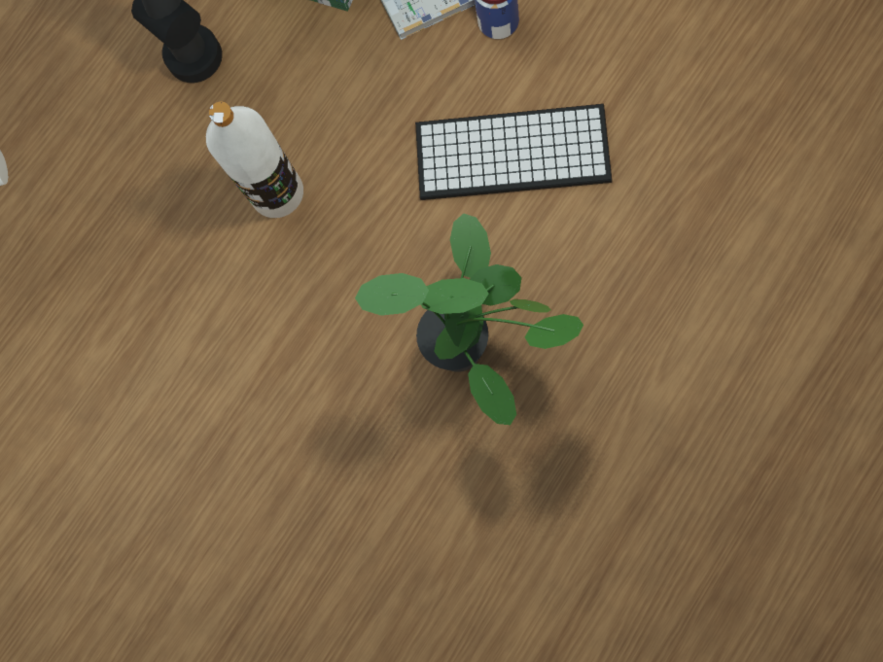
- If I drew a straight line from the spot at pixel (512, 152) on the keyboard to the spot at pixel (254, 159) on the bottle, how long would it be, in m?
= 0.42
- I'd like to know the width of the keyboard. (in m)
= 0.13
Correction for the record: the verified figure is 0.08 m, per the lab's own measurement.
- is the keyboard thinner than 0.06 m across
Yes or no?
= no
